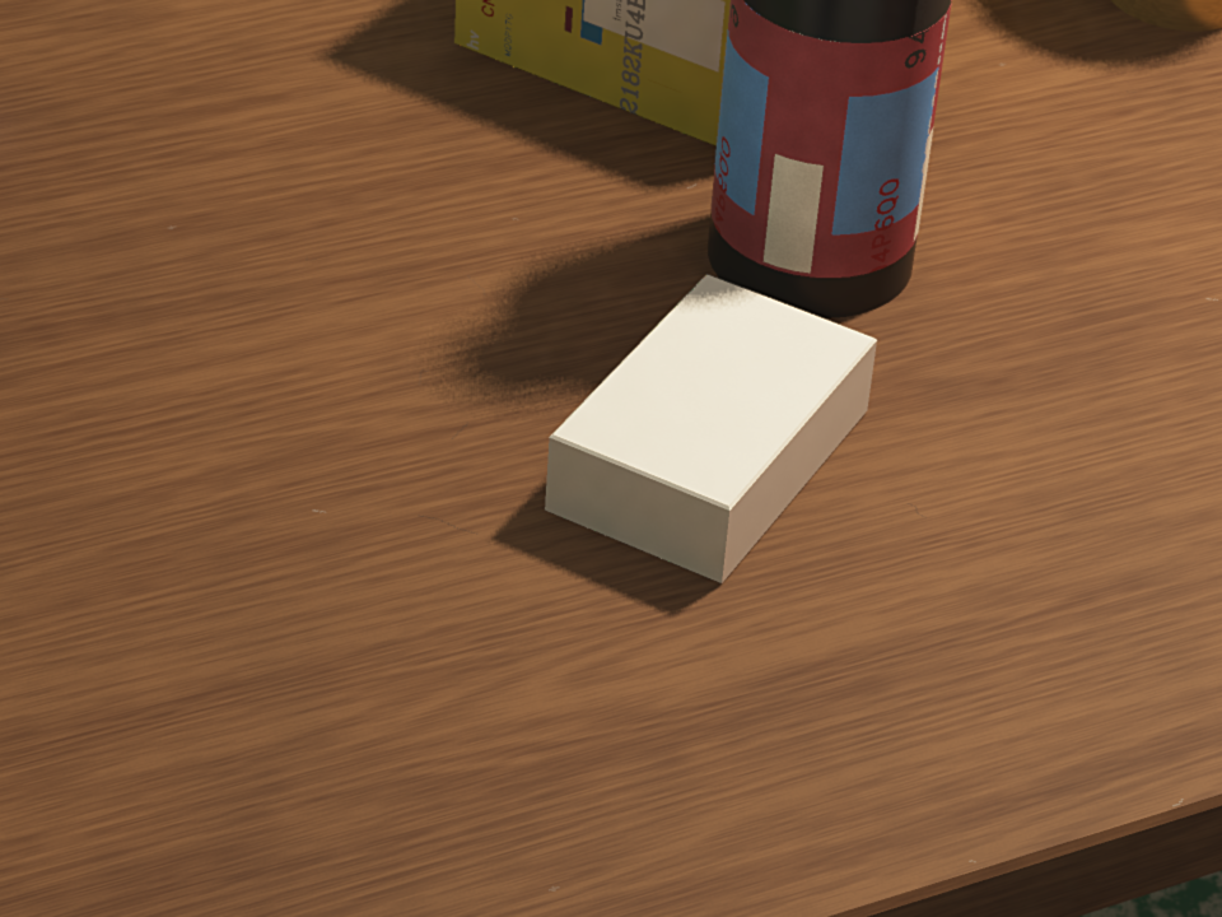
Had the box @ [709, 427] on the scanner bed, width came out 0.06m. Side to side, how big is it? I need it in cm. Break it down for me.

Physical size ≈ 6.0 cm (as stated)
So the width is 6.0 cm.
